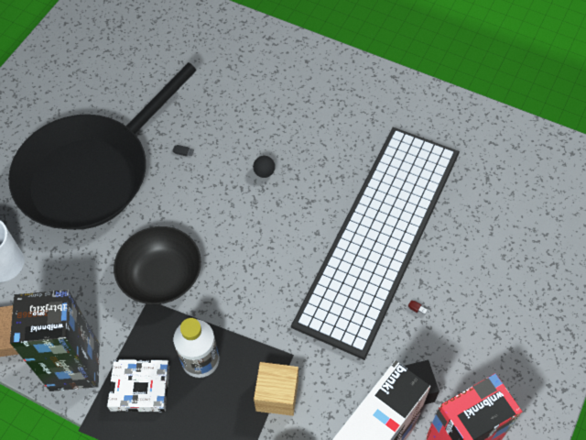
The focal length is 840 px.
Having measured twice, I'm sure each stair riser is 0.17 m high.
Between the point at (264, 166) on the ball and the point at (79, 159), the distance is 0.34 m.
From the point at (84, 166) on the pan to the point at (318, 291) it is 0.49 m.
